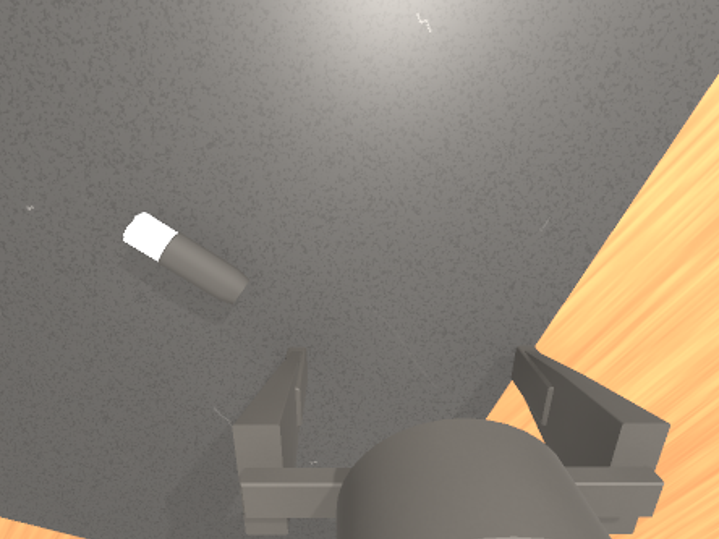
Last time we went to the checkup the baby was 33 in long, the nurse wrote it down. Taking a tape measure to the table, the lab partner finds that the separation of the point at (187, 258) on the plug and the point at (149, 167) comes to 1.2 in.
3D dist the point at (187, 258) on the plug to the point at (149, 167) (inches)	1.2
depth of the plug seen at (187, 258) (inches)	4.6
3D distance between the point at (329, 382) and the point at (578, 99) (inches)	4.9
